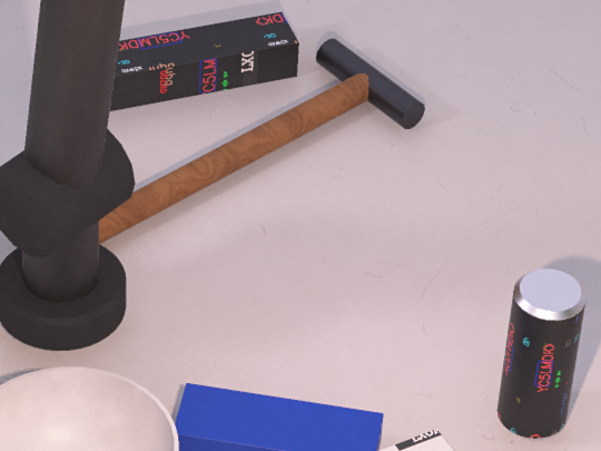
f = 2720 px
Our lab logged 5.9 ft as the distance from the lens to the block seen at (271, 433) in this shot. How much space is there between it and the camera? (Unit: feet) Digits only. 5.9
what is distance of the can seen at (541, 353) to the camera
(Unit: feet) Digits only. 5.9
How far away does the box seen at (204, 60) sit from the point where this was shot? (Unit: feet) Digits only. 6.8
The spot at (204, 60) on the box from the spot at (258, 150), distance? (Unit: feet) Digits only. 0.3
